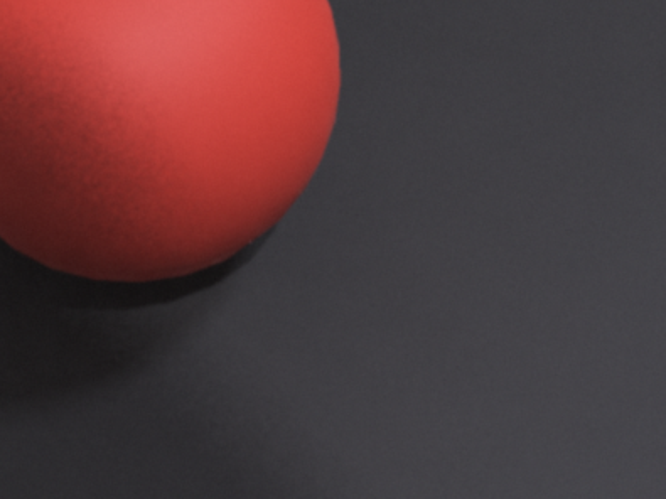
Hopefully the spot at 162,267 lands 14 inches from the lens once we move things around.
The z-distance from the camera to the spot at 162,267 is 10.8 inches.
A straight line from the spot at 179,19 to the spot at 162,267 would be 1.5 inches long.
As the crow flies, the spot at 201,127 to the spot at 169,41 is 0.5 inches.
